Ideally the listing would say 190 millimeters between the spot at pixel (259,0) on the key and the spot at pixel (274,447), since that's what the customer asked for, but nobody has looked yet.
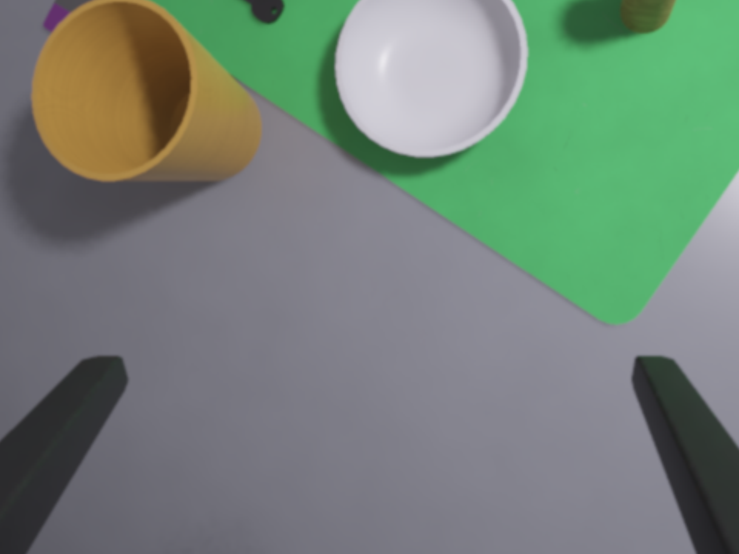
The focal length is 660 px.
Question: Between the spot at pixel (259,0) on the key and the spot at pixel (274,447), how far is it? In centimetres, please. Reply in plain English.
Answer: Going straight from the spot at pixel (259,0) on the key to the spot at pixel (274,447) covers 26.3 cm.

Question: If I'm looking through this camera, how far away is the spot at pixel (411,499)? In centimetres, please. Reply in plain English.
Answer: The spot at pixel (411,499) is at a depth of 37.1 cm.

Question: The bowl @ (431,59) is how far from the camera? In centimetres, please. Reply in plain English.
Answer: Seen from the camera, the bowl @ (431,59) lies at a depth of 36.2 cm.

